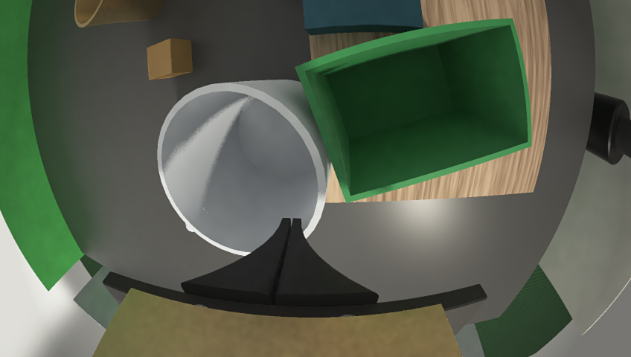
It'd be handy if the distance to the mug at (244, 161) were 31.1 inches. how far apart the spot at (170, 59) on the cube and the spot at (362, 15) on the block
5.5 inches
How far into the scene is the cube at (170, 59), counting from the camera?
5.1 inches
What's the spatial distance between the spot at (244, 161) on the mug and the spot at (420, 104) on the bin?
5.6 inches
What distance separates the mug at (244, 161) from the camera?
6.9 inches
